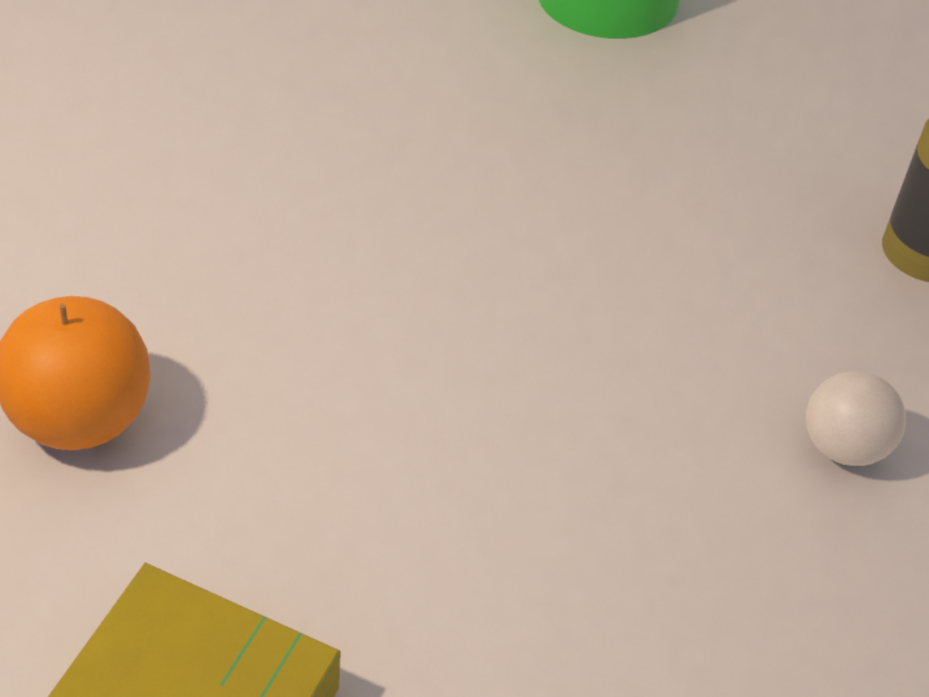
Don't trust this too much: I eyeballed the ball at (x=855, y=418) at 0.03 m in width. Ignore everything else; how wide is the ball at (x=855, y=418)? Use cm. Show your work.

Depth ≈ 66.3 cm
Endpoints: (806, 418), (905, 418)
Size in pixels = 905 - 806 = 99 px
Focal length ≈ 1600 px
Actual size = depth * size in pixels / focal length = 66.3 * 99 / 1600 = 4.1 cm
